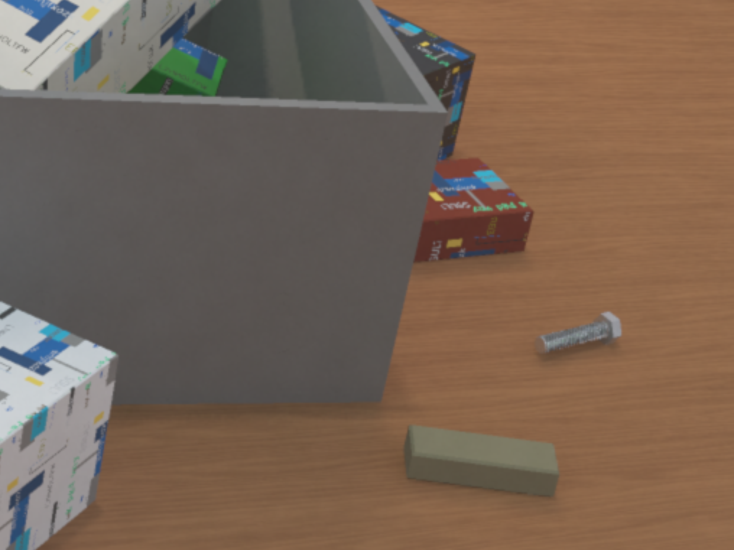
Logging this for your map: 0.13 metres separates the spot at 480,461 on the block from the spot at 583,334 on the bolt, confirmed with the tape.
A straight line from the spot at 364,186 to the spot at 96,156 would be 0.11 metres long.
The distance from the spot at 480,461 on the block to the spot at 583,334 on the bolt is 0.13 metres.
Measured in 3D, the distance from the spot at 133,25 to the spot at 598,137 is 0.34 metres.
